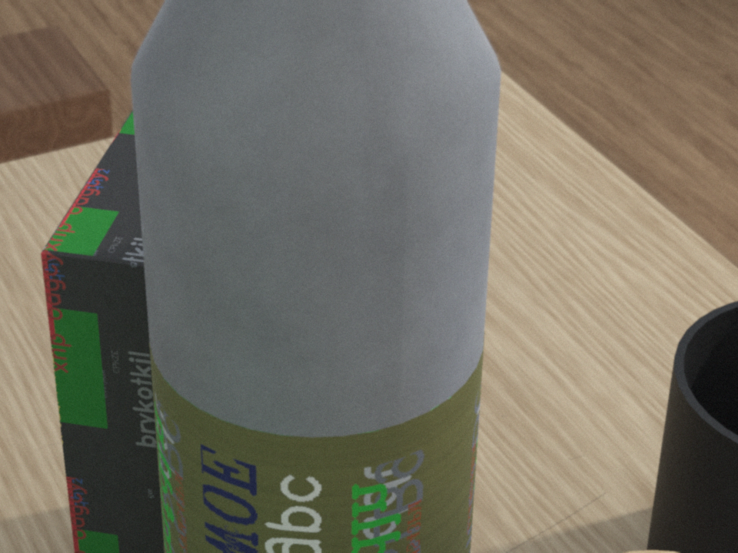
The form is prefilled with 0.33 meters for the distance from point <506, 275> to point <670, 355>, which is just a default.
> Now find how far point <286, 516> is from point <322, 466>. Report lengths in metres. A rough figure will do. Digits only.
0.02
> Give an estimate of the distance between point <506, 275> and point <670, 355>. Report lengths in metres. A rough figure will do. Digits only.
0.08
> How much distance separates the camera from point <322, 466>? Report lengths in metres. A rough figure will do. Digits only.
0.43
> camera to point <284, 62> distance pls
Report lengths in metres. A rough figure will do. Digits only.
0.38
